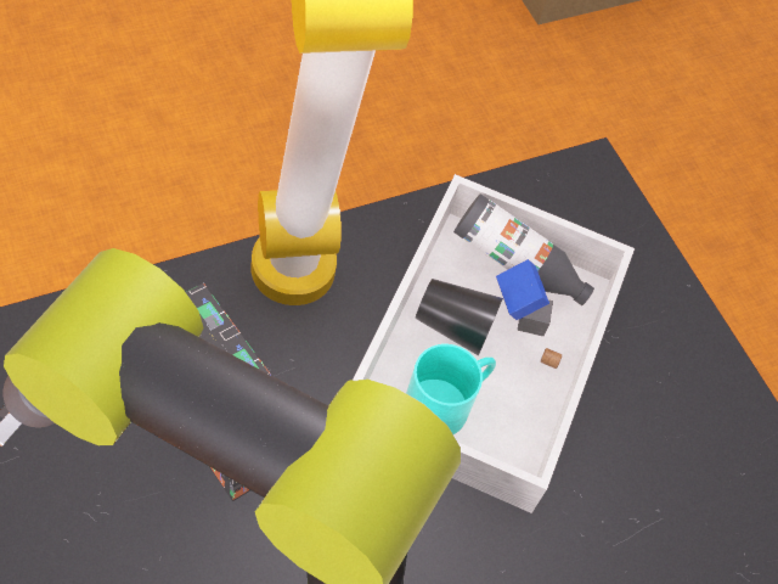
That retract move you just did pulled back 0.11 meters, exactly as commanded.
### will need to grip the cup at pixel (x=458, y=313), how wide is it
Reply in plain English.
0.09 meters or so.

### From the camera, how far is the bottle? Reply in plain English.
Looks like 1.55 meters.

